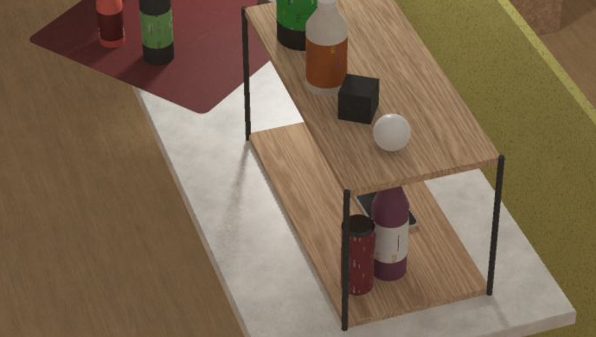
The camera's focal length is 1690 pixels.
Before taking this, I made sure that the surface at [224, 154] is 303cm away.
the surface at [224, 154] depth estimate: 303cm
